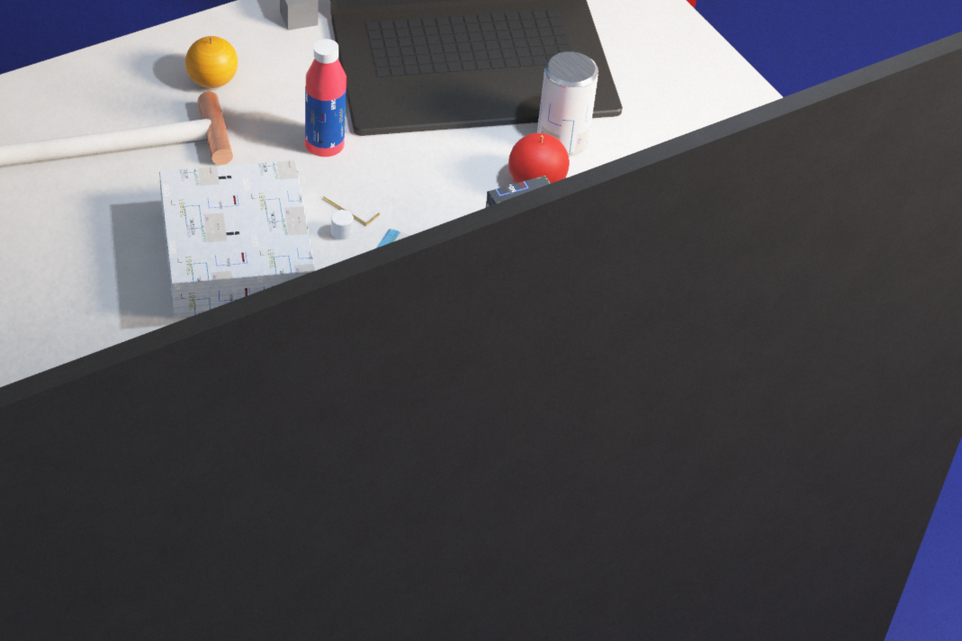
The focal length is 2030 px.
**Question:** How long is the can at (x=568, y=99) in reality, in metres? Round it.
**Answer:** 0.1 m.

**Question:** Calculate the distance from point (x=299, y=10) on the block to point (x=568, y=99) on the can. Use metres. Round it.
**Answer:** 0.4 m.

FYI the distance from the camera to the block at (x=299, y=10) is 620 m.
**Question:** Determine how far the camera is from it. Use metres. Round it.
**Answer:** 620 m can't be right. It looks like about 2.7 m.

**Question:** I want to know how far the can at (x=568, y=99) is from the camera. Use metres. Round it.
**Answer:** 2.5 m.

